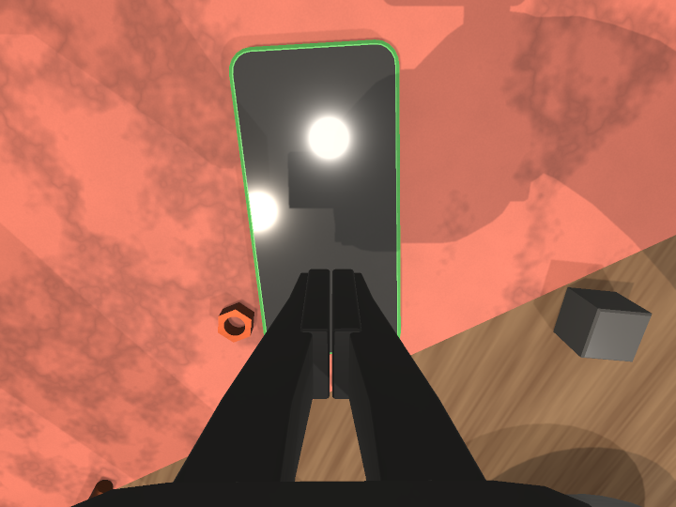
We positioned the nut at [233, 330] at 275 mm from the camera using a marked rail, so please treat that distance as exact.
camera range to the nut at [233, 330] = 275 mm
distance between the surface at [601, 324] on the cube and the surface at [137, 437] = 347 mm
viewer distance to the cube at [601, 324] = 247 mm
